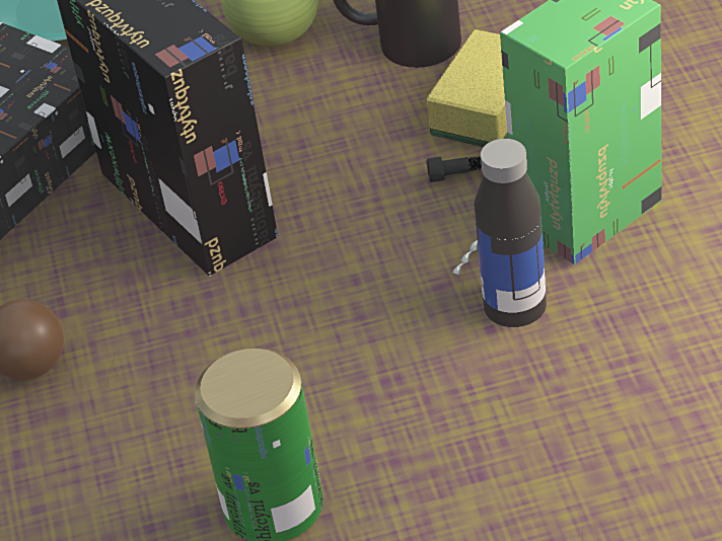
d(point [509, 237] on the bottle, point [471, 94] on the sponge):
22 centimetres
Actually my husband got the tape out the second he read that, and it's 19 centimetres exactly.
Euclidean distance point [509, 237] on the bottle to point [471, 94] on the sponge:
19 centimetres
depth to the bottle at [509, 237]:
118 centimetres
